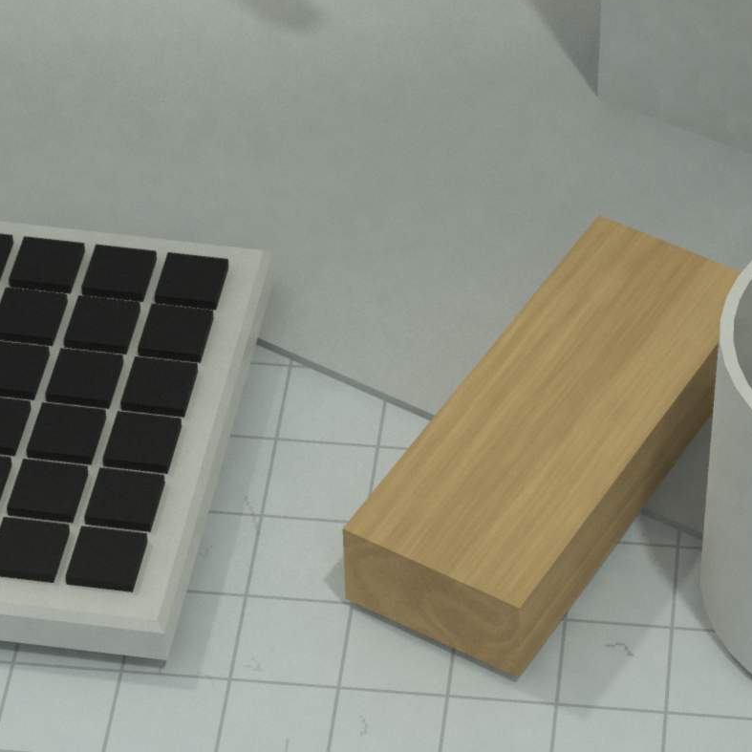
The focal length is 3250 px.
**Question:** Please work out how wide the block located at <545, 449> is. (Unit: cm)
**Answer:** 5.4 centimetres

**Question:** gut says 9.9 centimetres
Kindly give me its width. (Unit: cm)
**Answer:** 5.4 centimetres

